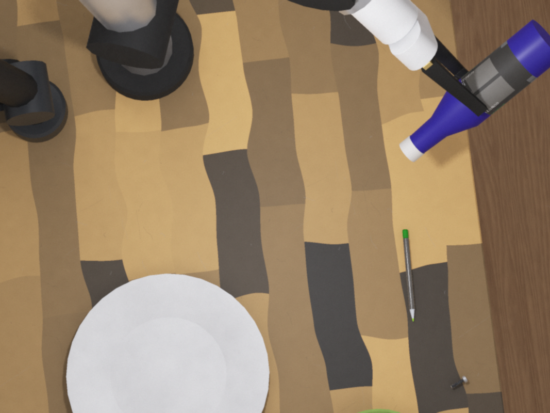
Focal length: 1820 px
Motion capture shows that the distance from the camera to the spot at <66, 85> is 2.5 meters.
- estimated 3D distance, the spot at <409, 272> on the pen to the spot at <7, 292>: 0.5 meters
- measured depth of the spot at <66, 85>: 2.5 meters
